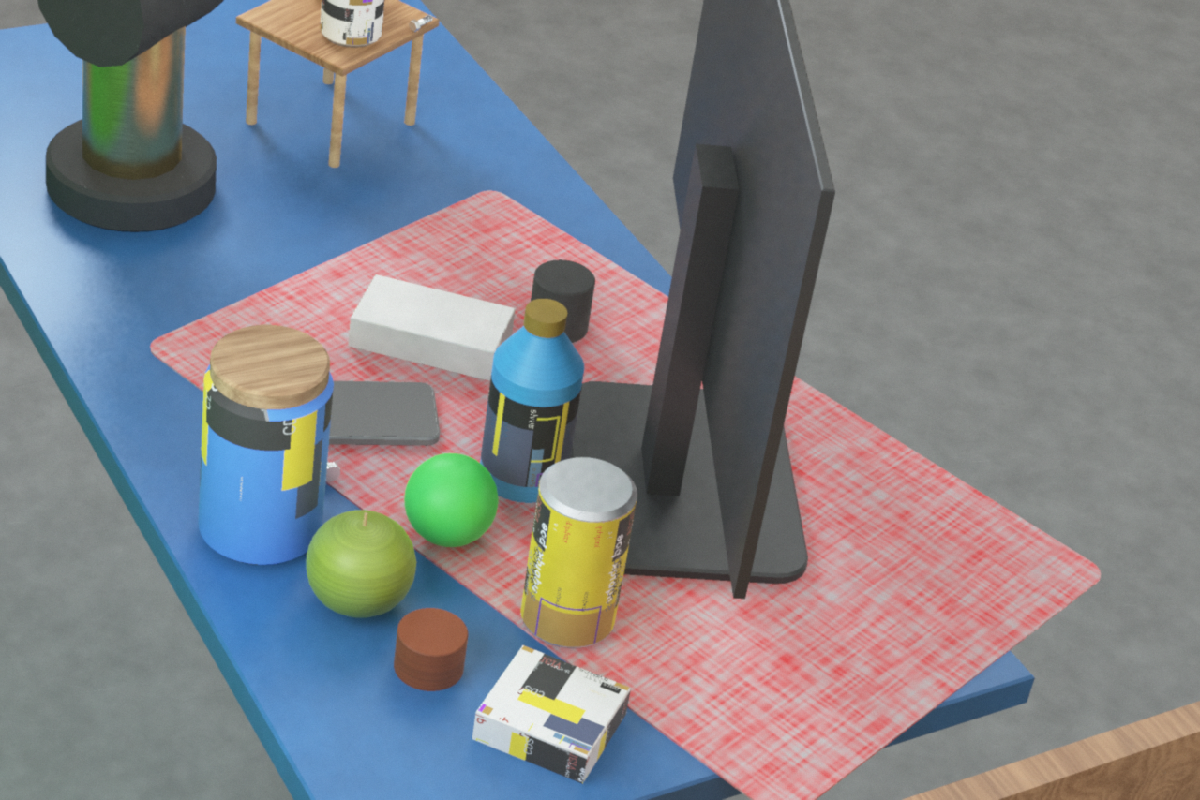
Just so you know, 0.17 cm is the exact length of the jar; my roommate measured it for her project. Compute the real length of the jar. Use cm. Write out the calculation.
0.17 cm can't be right, so I'll go by the picture.
Depth ≈ 169.0 cm
Opposite edges: (261, 564), (271, 325)
Size in the image = sqrt((271 - 261)^2 + (564 - 325)^2) = 239 px
Focal length ≈ 2450 px
Real size = depth * size in the image / focal length = 169.0 * 239 / 2450 = 16.5 cm
